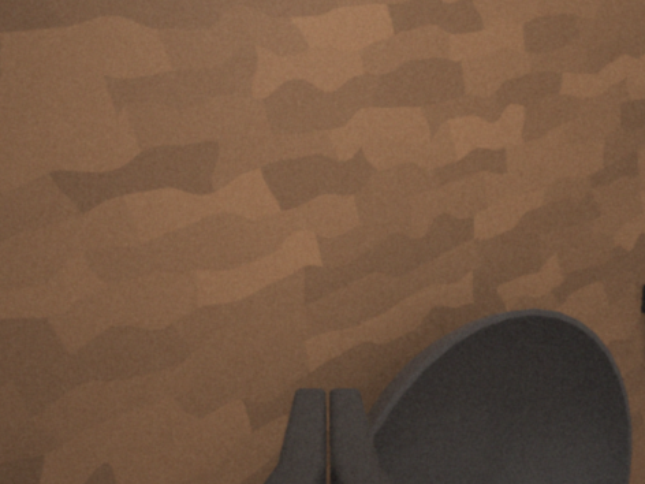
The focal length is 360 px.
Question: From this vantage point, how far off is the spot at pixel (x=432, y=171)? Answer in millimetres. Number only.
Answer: 181

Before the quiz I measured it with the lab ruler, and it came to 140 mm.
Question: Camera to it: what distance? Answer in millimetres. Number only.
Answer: 140

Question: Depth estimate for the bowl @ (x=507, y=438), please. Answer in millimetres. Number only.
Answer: 166

